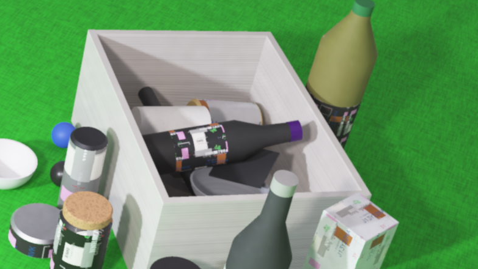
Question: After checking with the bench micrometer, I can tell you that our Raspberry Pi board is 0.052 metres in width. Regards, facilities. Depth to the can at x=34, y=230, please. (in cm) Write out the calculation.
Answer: True size ≈ 6.3 cm
Endpoints: (10, 225), (55, 234)
Size in the image = √((55 - 10)² + (234 - 225)²) = 46 px
Focal length ≈ 1240 px
Distance from the camera = focal length · true size / size in the image = 1240 · 6.3 / 46 = 169.8 cm
